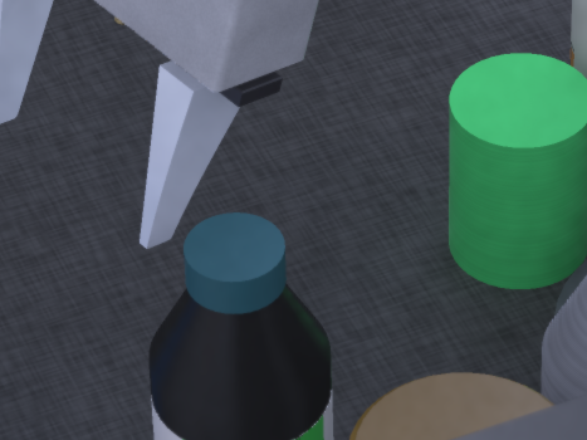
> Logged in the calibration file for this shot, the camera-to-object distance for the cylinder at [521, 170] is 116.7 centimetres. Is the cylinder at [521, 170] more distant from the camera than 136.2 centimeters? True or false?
false
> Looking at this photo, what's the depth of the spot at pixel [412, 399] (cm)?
96.1
